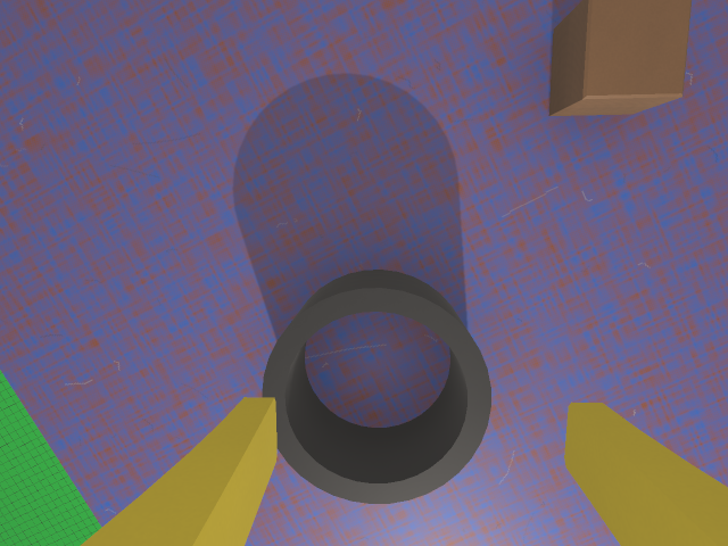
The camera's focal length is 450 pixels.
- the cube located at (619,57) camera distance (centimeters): 17.1
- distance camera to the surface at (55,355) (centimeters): 24.1
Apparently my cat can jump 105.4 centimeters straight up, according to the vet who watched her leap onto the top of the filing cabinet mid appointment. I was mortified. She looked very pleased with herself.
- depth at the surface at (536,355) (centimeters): 23
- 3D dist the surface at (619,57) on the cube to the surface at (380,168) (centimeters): 10.6
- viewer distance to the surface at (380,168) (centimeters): 21.9
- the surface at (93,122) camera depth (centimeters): 22.1
